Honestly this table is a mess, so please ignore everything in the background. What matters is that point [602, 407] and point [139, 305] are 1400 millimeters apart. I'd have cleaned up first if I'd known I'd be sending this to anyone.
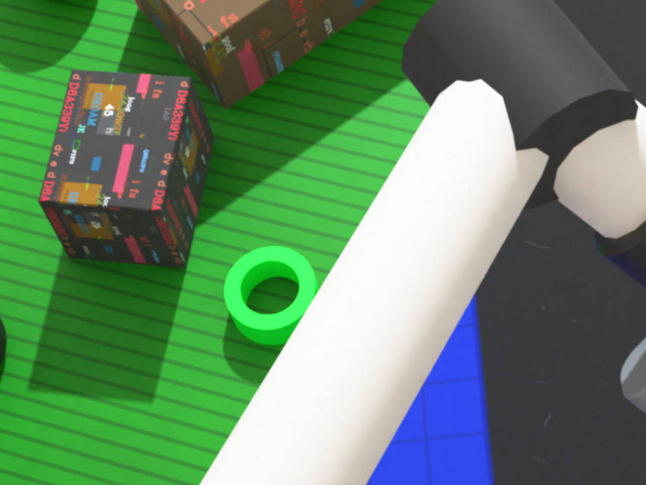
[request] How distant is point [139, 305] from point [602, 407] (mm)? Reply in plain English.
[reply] Measured point to point, point [602, 407] and point [139, 305] are 1400 millimeters apart.
